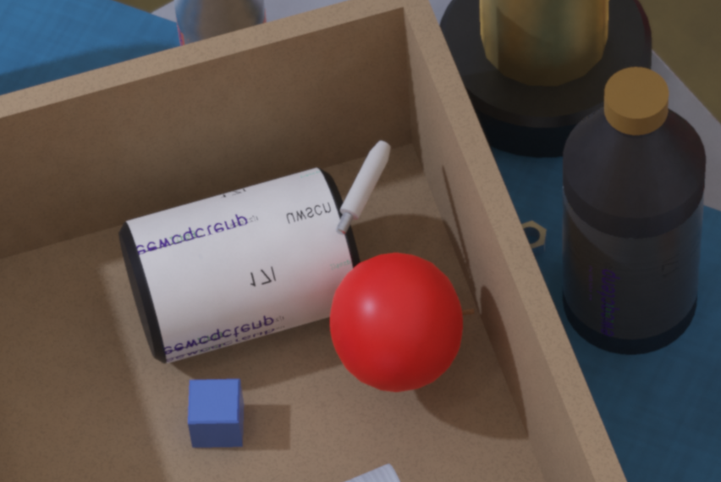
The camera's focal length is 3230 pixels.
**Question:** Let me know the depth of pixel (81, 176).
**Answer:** 165 cm

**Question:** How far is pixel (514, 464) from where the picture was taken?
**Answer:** 160 cm

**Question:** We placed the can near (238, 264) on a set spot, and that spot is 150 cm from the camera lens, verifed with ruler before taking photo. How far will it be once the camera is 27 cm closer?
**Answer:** 123 cm

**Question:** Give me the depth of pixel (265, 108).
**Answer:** 155 cm

